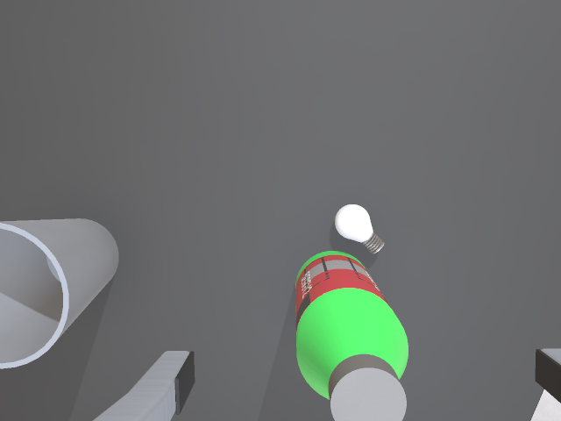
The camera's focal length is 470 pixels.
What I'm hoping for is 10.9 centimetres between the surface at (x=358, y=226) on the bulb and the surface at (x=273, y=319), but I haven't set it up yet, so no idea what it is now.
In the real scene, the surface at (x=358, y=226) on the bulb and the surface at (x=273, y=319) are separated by 9.8 centimetres, point to point.
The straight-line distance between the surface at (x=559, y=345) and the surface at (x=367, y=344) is 22.8 centimetres.
